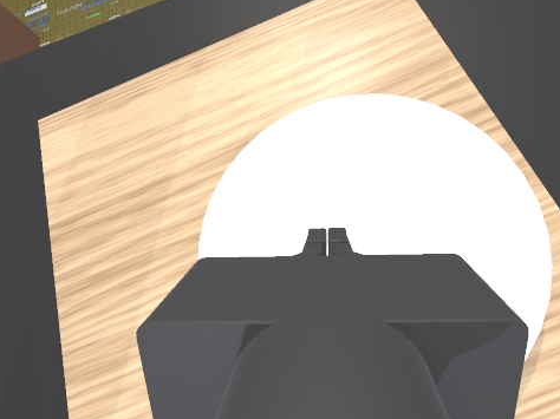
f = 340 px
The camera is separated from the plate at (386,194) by 20.3 cm.
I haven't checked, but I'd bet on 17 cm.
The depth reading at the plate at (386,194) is 20.3 cm.
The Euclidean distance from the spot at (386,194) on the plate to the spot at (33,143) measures 28.3 cm.
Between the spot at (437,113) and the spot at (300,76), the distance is 10.7 cm.
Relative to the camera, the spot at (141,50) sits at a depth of 30.3 cm.
